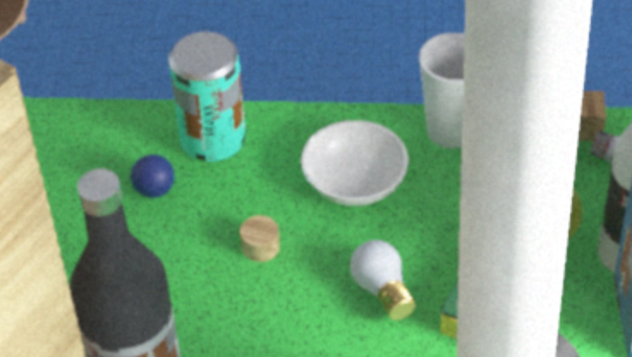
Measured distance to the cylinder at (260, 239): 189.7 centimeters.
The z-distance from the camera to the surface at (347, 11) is 344.3 centimeters.
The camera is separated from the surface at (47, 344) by 144.8 centimeters.
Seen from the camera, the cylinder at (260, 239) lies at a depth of 189.7 centimeters.
